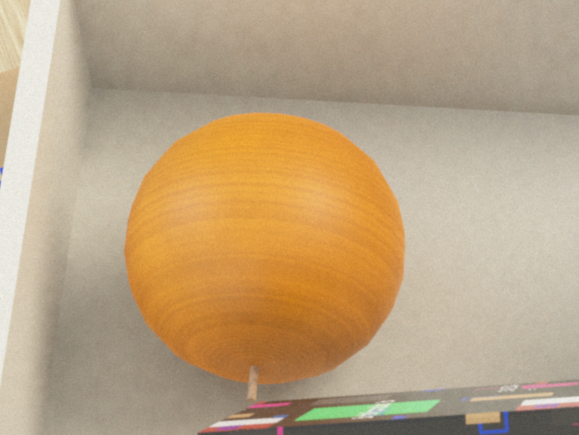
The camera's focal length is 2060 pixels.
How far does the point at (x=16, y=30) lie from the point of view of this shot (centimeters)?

about 68.9 cm

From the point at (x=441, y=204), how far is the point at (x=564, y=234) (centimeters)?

about 4 cm

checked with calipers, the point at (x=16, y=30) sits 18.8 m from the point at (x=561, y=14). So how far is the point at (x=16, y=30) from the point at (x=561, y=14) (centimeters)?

Roughly 18.8 cm. The 18.8 m figure must have the wrong number or unit.

